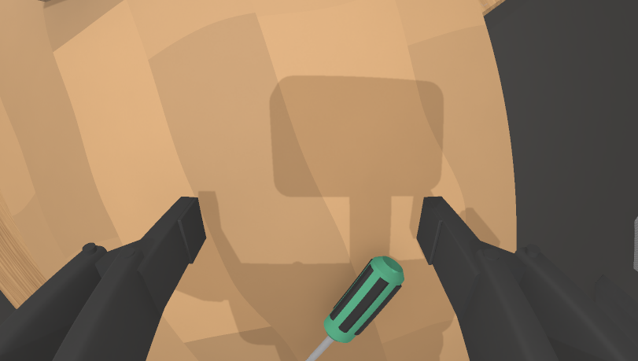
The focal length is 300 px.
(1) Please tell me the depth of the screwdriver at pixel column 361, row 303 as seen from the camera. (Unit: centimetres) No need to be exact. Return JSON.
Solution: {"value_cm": 12}
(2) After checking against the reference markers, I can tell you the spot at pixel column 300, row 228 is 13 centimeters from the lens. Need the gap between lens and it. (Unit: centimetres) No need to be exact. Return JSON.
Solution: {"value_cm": 13}
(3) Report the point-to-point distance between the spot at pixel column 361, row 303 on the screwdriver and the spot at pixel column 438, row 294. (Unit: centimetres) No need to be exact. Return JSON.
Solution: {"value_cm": 5}
